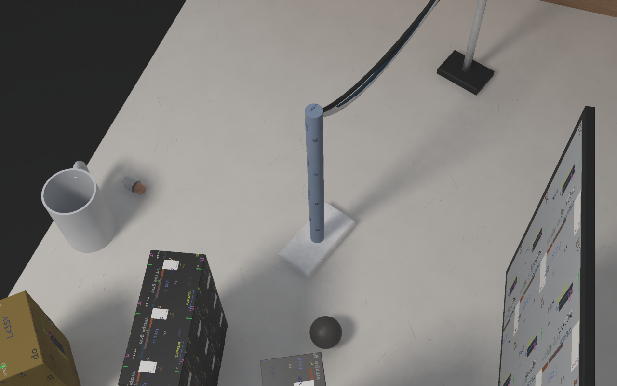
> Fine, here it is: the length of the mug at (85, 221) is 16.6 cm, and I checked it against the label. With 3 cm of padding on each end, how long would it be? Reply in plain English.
It works out to 22.6 cm.
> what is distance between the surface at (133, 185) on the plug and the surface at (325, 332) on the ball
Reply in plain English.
The straight-line distance between the surface at (133, 185) on the plug and the surface at (325, 332) on the ball is 48.6 cm.
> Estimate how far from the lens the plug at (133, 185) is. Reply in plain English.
The range from the camera to the plug at (133, 185) is 142.8 cm.
